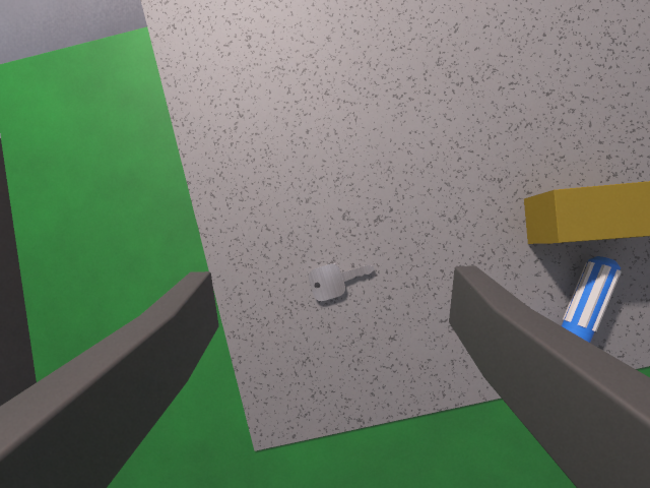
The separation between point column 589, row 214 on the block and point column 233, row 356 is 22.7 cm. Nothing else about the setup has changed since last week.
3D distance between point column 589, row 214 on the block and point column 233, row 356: 22.7 cm
